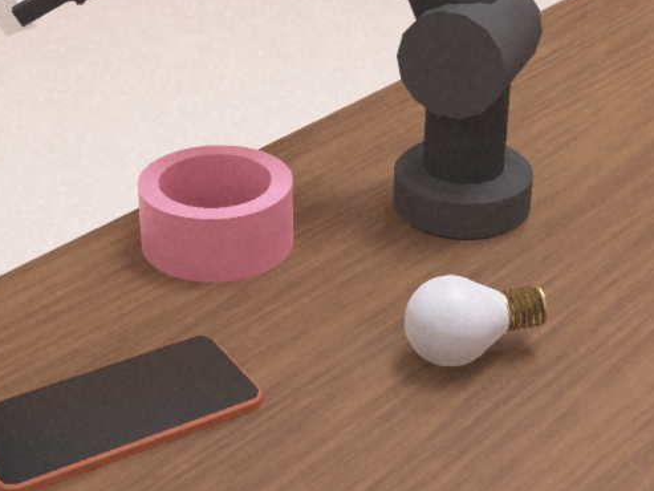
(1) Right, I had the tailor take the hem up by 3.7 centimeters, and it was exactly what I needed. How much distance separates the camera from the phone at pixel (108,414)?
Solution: 80 centimeters.
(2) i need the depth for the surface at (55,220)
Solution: 228.6 centimeters.
